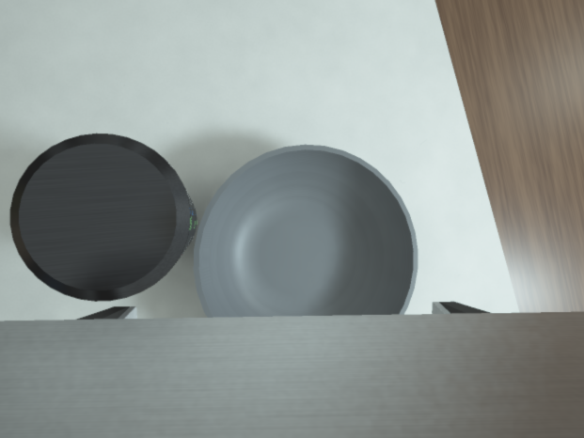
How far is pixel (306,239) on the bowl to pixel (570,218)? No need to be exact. approx. 21 centimetres
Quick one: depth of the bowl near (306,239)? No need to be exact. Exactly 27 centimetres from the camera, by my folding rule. 27 centimetres
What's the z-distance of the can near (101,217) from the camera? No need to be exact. approx. 13 centimetres
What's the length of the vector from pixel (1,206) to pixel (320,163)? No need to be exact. approx. 18 centimetres
